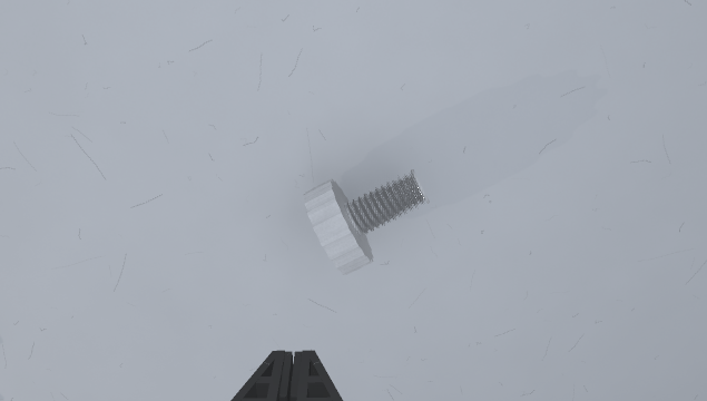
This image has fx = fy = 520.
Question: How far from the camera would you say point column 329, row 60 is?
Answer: Approximately 21.1 centimetres.

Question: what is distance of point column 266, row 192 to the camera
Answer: Approximately 22.9 centimetres.

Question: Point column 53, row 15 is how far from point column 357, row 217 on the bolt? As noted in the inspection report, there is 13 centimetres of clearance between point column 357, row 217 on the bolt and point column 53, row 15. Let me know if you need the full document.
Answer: 13 centimetres.

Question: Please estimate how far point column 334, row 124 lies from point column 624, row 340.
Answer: Approximately 17 centimetres.

